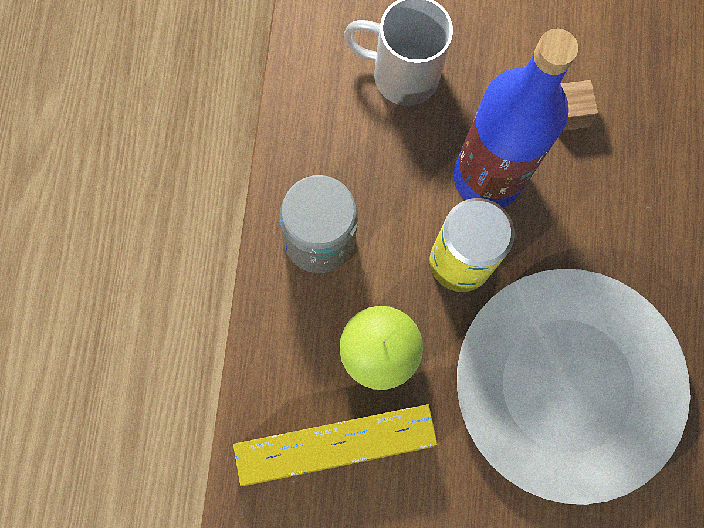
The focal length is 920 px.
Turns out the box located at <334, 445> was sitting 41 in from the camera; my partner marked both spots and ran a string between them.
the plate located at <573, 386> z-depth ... 44 in
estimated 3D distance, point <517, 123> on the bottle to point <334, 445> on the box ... 16 in
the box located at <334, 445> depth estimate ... 41 in
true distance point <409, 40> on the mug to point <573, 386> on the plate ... 19 in
